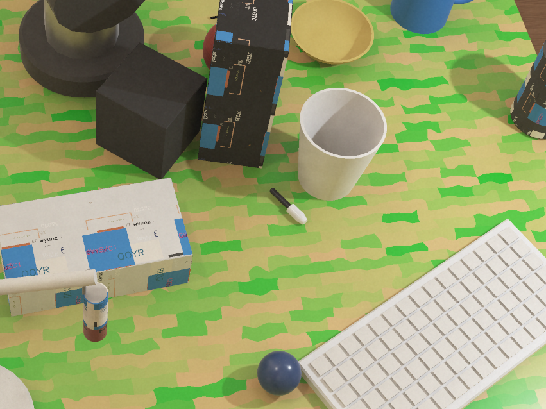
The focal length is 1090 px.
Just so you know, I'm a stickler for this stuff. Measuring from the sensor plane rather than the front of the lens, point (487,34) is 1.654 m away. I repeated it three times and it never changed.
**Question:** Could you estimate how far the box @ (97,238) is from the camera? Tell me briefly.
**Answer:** 1.288 m.

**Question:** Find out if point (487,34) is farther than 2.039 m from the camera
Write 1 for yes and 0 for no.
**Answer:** 0

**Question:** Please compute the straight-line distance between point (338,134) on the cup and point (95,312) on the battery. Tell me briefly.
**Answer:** I get 0.565 m.

